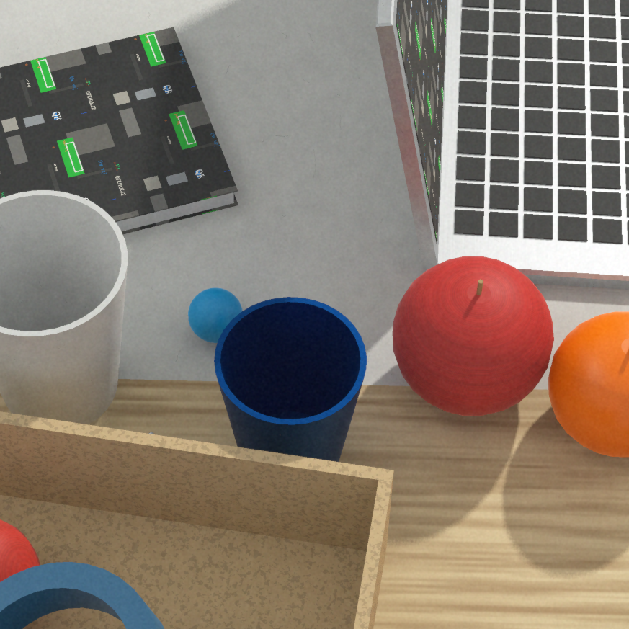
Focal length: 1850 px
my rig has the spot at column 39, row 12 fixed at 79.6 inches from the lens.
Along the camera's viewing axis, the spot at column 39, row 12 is 79.6 inches out.
